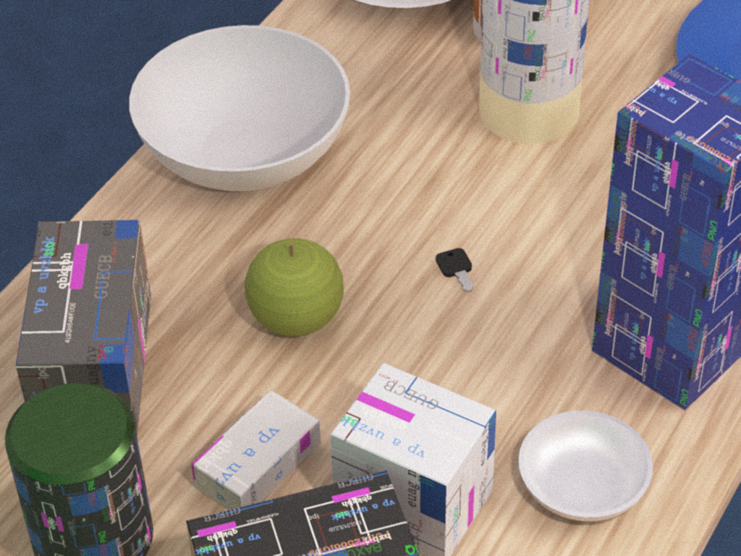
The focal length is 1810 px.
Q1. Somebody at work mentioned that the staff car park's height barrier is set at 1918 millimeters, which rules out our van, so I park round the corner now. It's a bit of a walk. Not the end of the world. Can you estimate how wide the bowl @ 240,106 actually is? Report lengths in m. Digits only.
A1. 0.157

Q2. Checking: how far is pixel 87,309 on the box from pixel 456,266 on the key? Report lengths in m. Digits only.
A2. 0.267

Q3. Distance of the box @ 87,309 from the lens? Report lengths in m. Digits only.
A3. 1.144

